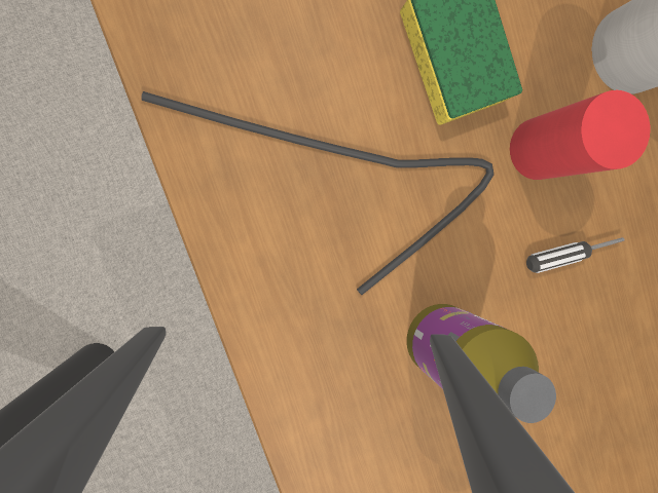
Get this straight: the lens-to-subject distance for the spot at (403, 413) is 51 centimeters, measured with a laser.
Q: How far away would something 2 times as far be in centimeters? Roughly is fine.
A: 102 centimeters
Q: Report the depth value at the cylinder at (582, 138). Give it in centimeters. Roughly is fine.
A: 40 centimeters
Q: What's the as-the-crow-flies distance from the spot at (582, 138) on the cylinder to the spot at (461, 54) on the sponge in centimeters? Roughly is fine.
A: 14 centimeters
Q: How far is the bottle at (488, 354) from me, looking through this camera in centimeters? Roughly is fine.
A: 37 centimeters
